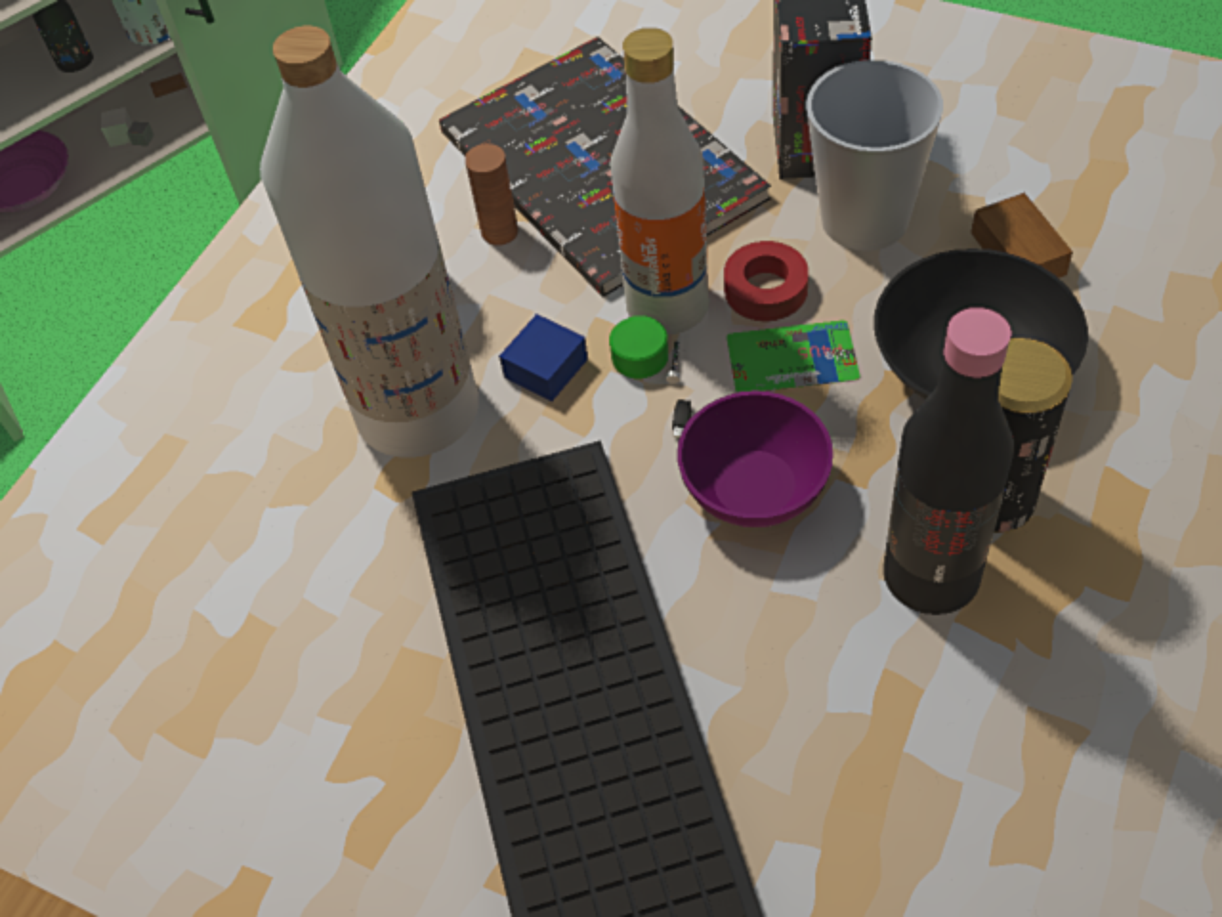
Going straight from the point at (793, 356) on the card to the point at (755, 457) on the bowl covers 9 centimeters.
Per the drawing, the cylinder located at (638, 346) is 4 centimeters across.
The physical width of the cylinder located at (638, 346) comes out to 4 centimeters.
